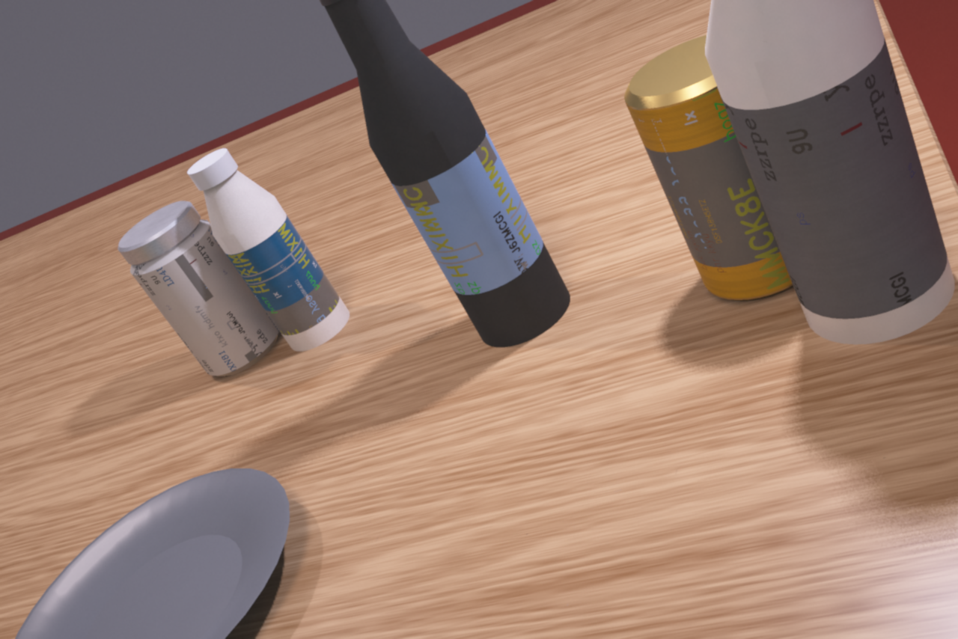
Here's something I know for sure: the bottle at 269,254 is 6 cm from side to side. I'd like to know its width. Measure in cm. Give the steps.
Actual size = 6.0 cm (given)
No estimate is needed, so the answer is 6.0 cm.
